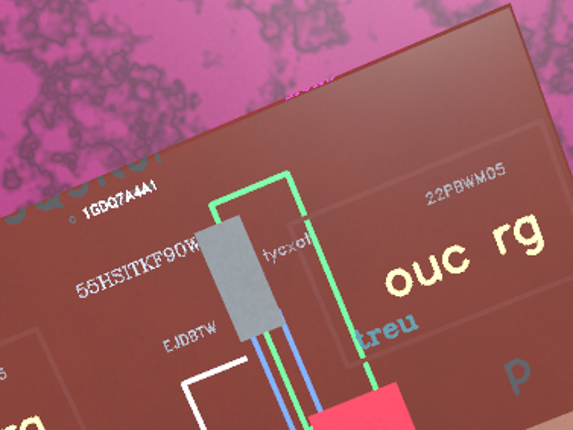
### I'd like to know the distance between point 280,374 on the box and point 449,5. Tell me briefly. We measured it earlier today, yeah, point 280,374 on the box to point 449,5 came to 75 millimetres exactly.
75 millimetres

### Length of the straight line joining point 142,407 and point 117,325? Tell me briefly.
I get 15 millimetres.

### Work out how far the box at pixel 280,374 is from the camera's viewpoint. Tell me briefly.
107 millimetres from the camera.

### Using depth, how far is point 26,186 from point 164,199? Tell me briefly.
It comes to 37 millimetres.

